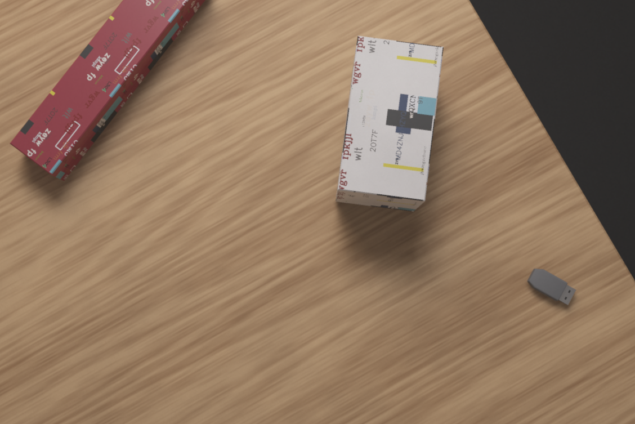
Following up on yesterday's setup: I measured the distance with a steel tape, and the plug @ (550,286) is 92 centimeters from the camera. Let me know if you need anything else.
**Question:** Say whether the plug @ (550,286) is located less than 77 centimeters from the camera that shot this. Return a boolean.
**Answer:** false

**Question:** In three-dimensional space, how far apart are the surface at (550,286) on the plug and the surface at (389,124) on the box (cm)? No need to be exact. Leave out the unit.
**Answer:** 26

